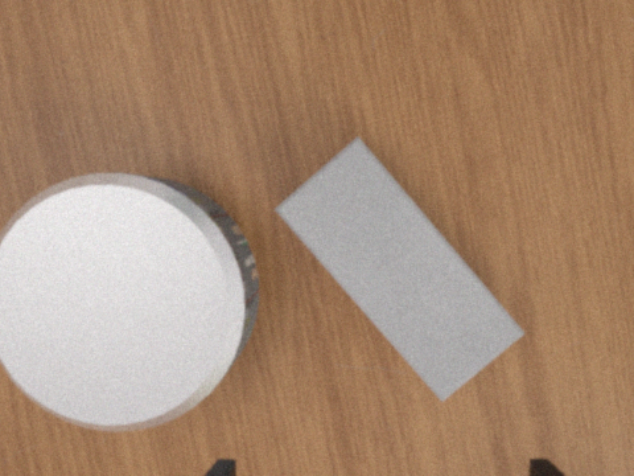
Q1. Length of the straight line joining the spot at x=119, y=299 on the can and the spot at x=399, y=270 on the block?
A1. around 91mm

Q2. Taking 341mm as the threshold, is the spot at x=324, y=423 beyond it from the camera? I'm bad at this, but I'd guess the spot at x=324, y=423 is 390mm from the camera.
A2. no

